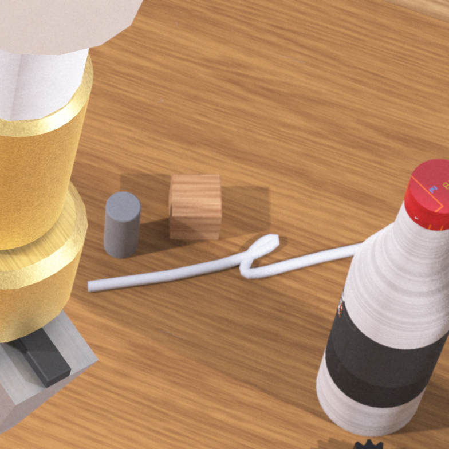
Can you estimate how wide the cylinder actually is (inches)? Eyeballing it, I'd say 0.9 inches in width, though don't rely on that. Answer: 0.8 inches.
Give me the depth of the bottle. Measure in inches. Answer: 38.4 inches.
